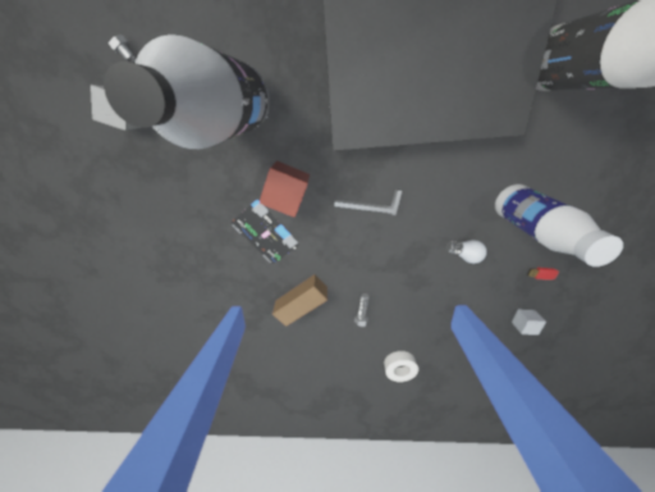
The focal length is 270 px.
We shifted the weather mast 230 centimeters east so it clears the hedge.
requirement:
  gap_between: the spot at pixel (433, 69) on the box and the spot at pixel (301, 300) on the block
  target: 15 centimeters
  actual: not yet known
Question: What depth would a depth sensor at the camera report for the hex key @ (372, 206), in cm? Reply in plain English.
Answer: About 36 centimeters.

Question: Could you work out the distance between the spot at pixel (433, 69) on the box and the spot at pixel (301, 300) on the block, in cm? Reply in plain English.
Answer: Just about 32 centimeters.

